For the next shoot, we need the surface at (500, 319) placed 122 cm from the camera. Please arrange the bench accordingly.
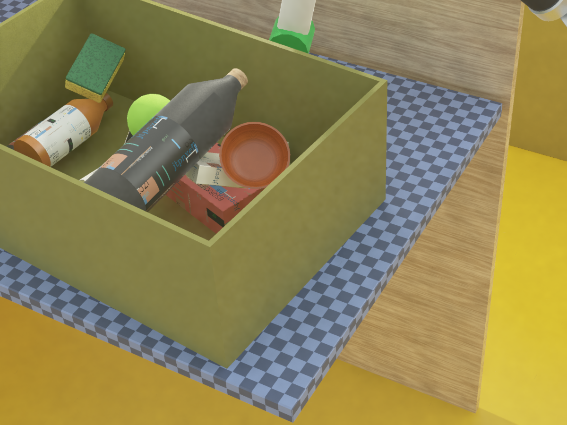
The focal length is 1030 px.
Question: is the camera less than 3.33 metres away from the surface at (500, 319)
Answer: yes

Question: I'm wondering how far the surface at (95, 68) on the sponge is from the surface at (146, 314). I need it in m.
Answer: 0.47

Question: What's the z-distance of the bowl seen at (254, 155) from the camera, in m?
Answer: 1.47

